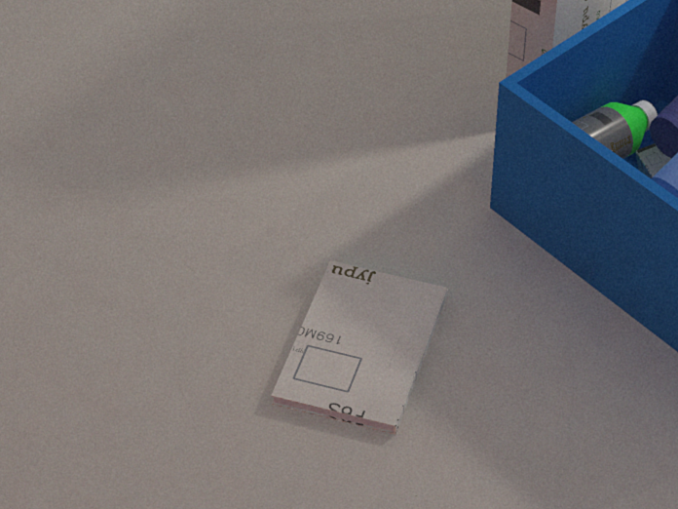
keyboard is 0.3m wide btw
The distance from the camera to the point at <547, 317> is 1.7m.
